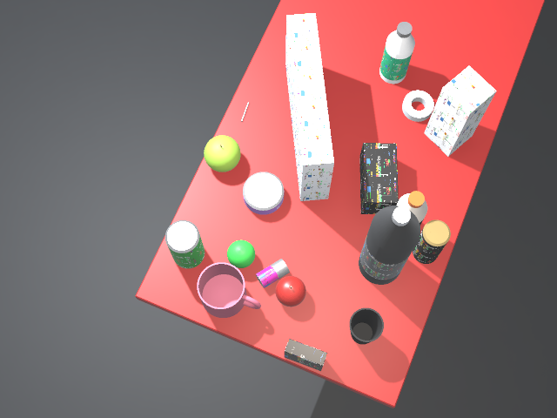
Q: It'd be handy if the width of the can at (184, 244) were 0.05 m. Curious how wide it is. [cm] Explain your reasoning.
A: Depth: about 154.3 cm
Opposite edges: (169, 249), (200, 239)
Apparent span = sqrt((200 - 169)^2 + (249 - 239)^2) = 33 px
Focal length: about 810 px
Real span = depth * apparent span / focal length = 154.3 * 33 / 810 = 6.3 cm
